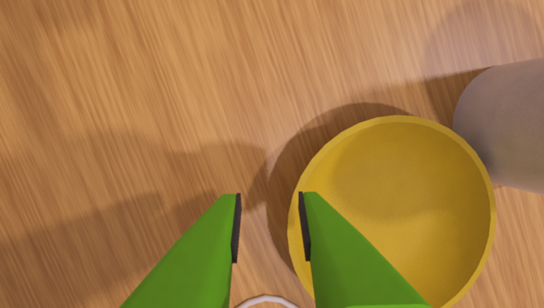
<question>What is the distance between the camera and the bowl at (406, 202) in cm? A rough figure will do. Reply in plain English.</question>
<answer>I'd say 20 cm.</answer>
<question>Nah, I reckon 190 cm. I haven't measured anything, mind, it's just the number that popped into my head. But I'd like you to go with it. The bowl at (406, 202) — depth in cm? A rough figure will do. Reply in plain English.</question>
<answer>I'd say 20 cm.</answer>
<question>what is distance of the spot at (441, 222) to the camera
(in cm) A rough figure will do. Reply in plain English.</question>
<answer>It's about 20 cm away.</answer>
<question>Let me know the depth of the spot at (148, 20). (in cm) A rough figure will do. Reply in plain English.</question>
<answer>Somewhere near 17 cm.</answer>
